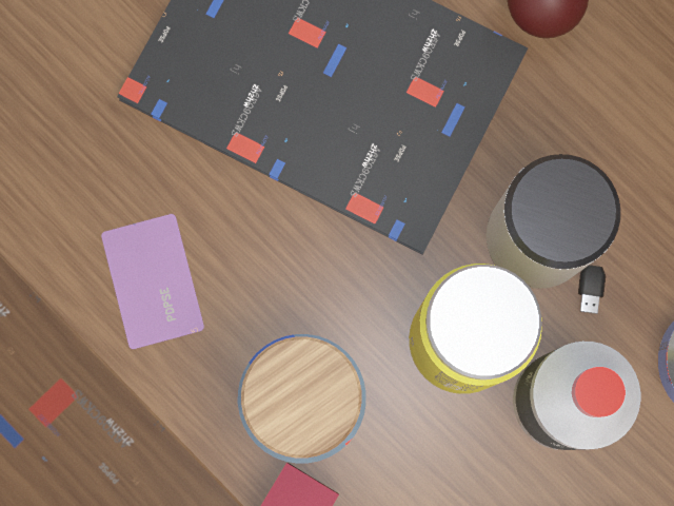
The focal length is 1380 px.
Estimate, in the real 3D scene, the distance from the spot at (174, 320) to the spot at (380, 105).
8.3 inches.
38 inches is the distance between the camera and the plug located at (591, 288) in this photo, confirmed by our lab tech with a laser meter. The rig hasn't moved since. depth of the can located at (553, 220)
34.2 inches.
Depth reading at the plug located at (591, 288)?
38 inches.
